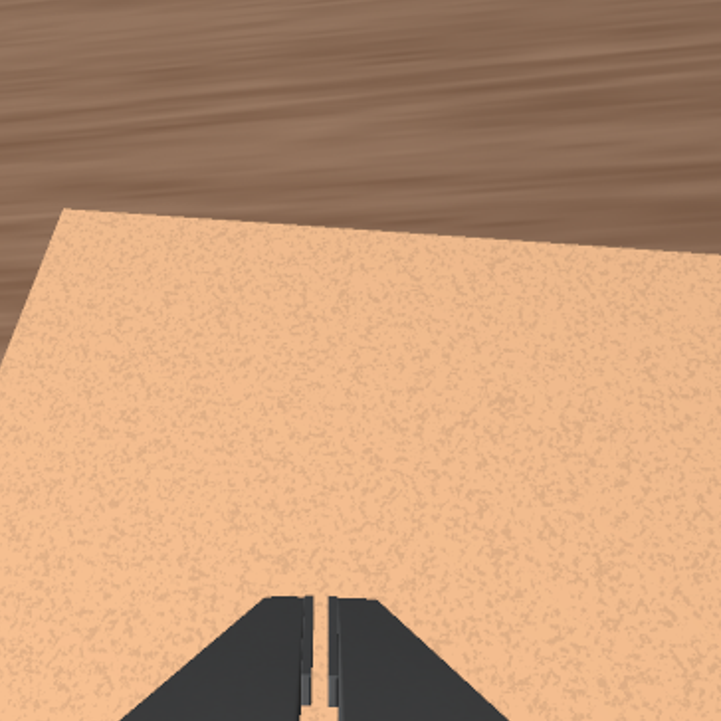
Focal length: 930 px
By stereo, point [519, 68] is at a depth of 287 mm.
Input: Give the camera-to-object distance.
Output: 287 mm
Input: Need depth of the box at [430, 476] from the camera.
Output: 165 mm
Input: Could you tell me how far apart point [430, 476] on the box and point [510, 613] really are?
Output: 26 mm
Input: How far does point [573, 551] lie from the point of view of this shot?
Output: 157 mm
